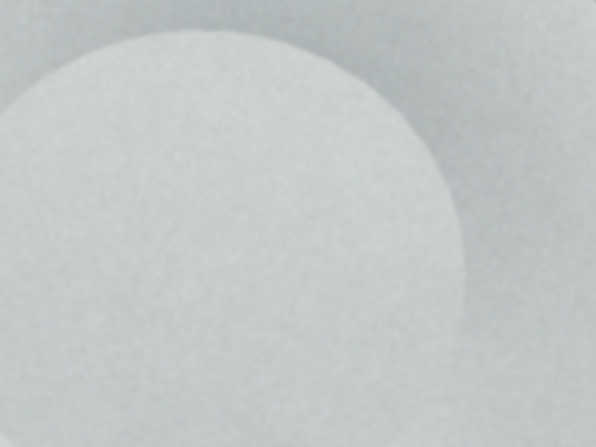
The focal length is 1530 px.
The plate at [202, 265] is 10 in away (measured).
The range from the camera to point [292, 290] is 10.1 in.
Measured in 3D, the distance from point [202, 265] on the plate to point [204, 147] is 0.8 in.
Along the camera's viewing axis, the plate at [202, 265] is 10 in out.
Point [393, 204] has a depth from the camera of 9.9 in.
